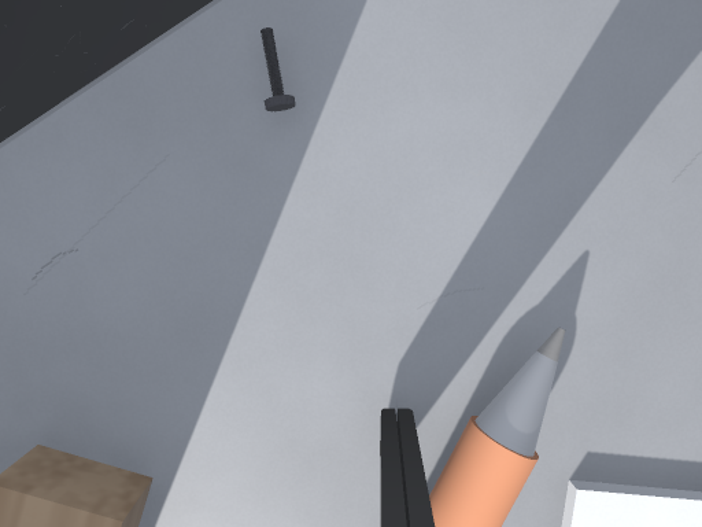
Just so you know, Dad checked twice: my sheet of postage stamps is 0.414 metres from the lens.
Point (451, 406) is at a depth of 0.132 metres.
